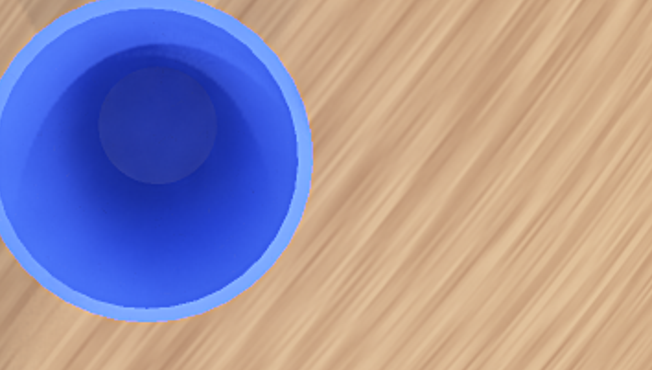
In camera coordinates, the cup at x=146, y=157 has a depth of 24.1 centimeters.
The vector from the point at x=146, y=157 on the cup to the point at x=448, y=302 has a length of 12.9 centimeters.
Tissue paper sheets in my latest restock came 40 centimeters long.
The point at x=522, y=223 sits 27.9 centimeters from the camera.
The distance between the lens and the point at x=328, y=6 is 25.1 centimeters.
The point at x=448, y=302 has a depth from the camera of 27.8 centimeters.
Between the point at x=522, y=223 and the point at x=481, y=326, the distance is 4.4 centimeters.
